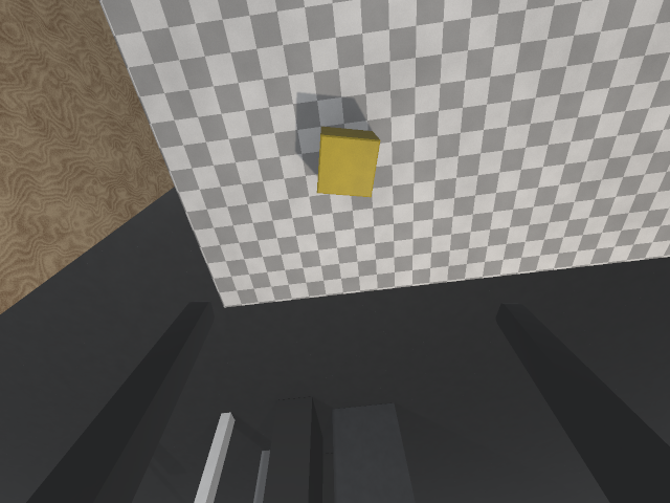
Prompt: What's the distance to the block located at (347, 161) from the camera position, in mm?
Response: Its depth is about 230 millimetres.

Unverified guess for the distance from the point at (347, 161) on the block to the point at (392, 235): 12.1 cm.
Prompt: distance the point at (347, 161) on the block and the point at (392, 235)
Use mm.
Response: Around 112 millimetres.

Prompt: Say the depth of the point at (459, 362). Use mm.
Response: 1743 millimetres, roughly.

